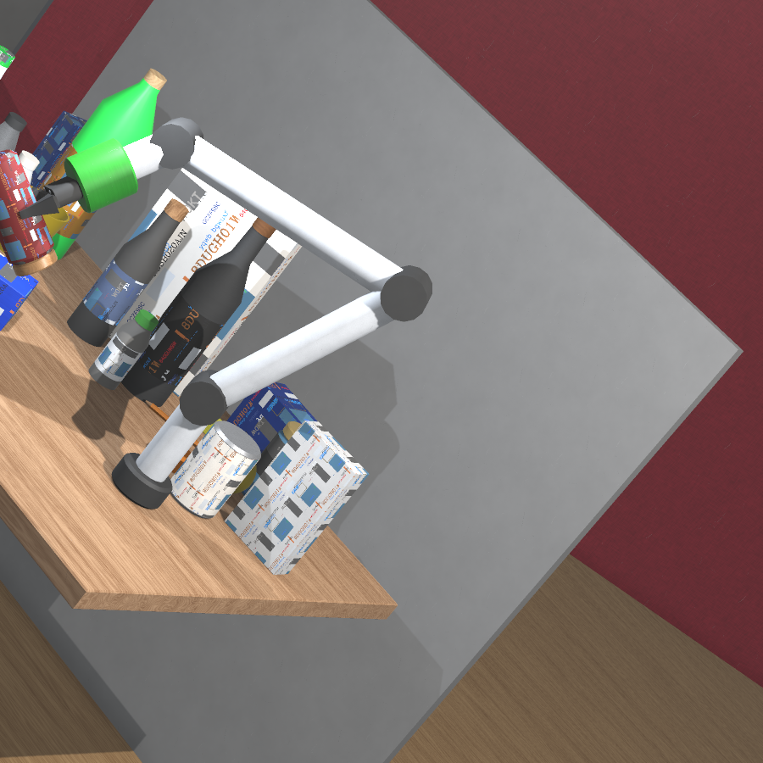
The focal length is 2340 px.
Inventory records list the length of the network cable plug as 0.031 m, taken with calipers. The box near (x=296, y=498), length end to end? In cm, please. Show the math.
Distance from the camera ~ 299.9 cm
Edges: (252, 551), (339, 443)
Apparent size = sqrt((339 - 252)**2 + (551 - 443)**2) = 139 px
Actual size = distance from the camera * apparent size / focal length = 299.9 * 139 / 2340 = 17.8 cm
